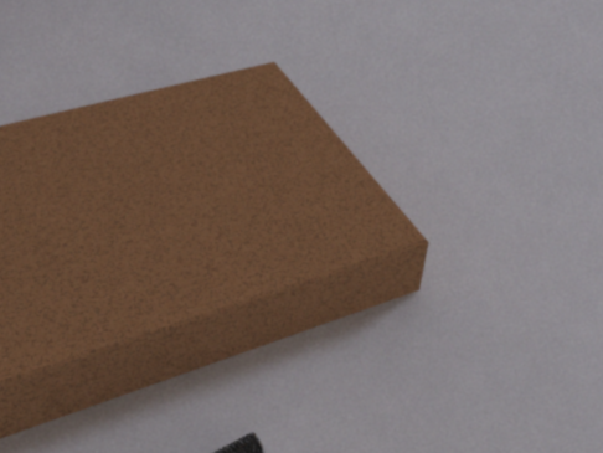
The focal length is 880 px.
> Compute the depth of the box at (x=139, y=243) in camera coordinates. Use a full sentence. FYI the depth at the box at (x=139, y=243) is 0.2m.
Measured from the camera, the box at (x=139, y=243) is 0.2m away.
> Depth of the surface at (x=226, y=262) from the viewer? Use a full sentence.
The range from the camera to the surface at (x=226, y=262) is 0.197m.
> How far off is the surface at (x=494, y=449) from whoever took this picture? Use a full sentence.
In camera coordinates, the surface at (x=494, y=449) has a depth of 0.184m.
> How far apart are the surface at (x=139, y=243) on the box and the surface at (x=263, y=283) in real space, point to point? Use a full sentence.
Between the surface at (x=139, y=243) on the box and the surface at (x=263, y=283), the distance is 0.031m.
